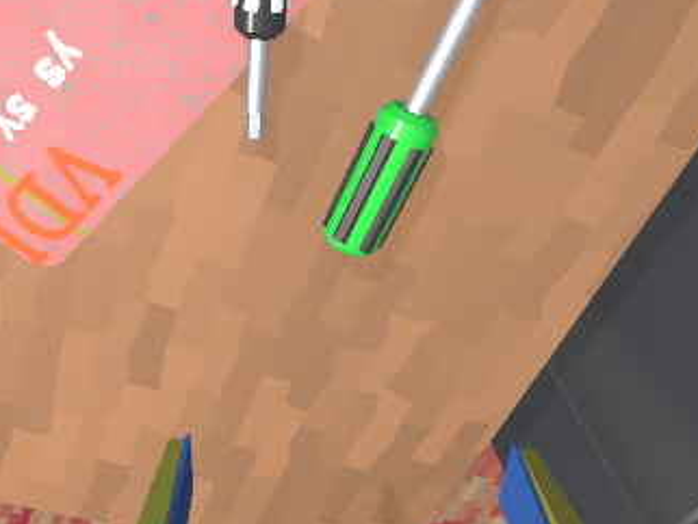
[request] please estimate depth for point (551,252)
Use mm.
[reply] 309
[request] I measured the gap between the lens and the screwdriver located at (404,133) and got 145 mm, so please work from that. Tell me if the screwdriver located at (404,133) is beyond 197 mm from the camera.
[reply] No
